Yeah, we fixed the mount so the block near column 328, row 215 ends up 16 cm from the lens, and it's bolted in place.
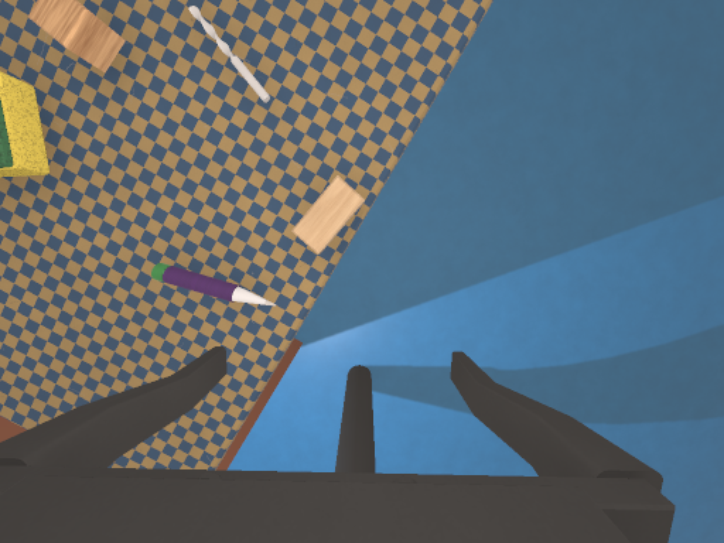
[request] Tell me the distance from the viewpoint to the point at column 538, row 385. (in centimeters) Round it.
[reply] 76 cm
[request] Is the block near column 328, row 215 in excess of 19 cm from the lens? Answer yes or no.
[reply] No
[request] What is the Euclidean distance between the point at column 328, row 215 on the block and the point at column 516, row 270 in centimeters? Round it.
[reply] 72 cm
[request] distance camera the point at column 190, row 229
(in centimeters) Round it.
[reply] 17 cm
